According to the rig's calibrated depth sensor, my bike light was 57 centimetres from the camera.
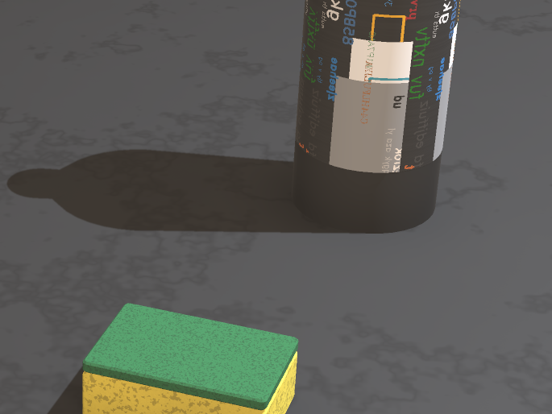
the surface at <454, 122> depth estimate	108.5 centimetres
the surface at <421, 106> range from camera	90.8 centimetres
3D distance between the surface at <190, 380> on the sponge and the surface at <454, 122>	41.4 centimetres
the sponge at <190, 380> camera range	72.9 centimetres
